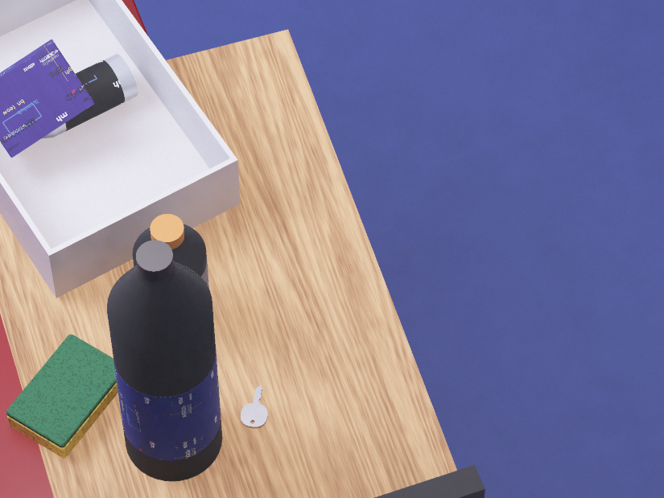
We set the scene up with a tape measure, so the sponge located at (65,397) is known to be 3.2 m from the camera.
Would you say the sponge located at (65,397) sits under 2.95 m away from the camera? No
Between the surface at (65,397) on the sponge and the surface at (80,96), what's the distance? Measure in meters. The direct distance between the surface at (65,397) on the sponge and the surface at (80,96) works out to 0.4 m.
